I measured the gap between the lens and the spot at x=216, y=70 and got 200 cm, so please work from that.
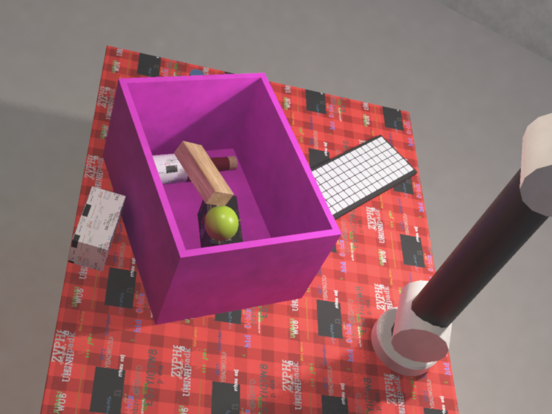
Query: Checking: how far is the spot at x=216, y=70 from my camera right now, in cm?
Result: 200 cm.
